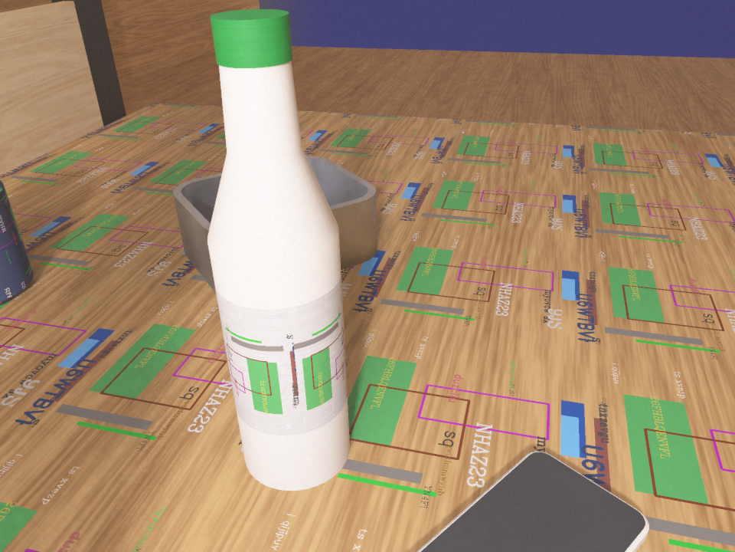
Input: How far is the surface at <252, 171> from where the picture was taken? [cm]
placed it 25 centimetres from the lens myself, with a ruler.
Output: 25 centimetres.
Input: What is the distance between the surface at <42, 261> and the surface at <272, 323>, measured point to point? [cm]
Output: 37.6 centimetres.
